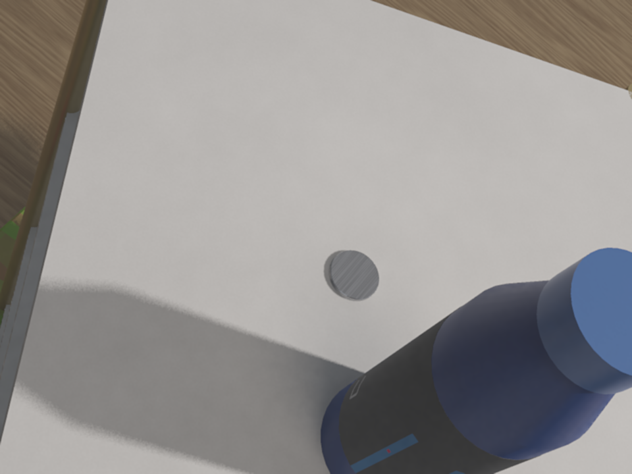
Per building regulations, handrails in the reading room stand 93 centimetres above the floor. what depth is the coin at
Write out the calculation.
Actual size ≈ 1.8 cm
Endpoints: (335, 257), (372, 293)
Apparent size = √((372 − 335)² + (293 − 257)²) = 52 px
Focal length ≈ 980 px
Distance from the camera = focal length × actual size ÷ apparent size = 980 × 1.8 ÷ 52 = 33.9 cm
